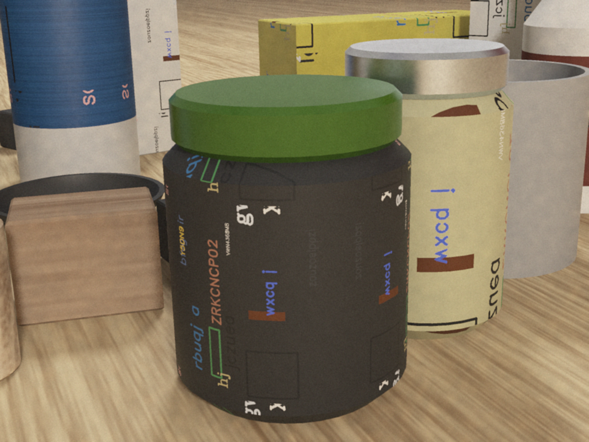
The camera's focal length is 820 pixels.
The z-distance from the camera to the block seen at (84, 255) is 12.2 in.
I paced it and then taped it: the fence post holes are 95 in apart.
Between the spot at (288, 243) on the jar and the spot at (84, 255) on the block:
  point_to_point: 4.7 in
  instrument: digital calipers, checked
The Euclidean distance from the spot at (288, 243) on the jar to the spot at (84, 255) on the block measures 4.7 in.
